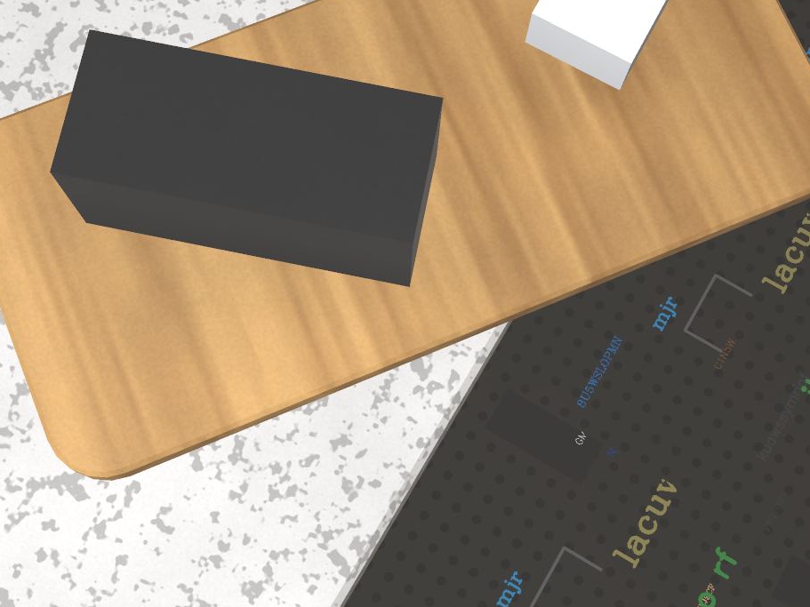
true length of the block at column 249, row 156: 0.072m
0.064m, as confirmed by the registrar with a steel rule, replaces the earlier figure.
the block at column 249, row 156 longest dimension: 0.064m
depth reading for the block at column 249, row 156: 0.243m
